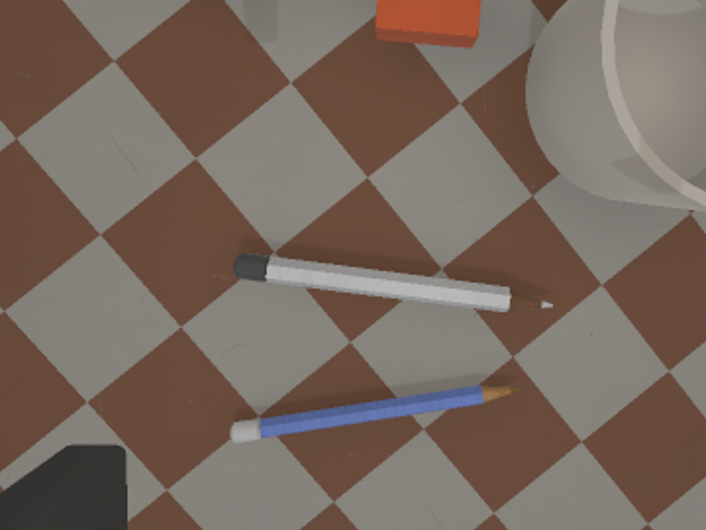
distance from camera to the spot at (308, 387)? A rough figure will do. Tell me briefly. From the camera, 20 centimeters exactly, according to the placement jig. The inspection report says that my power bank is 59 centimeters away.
Depth: 20 centimeters.

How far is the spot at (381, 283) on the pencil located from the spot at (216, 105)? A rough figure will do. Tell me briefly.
8 centimeters

